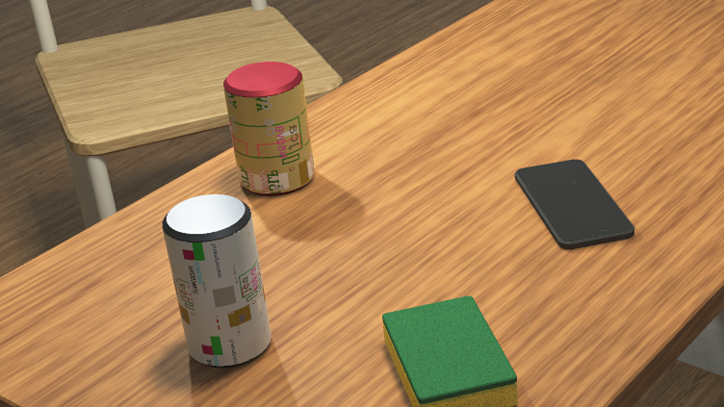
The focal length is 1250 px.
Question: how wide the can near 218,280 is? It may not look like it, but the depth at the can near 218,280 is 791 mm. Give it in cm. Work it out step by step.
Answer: Depth: about 79.1 cm (as stated)
Edges: (175, 289), (260, 272)
Span in the image = sqrt((260 - 175)^2 + (289 - 272)^2) = 87 px
Physical span = depth * span in the image / focal length = 79.1 * 87 / 1250 = 5.5 cm
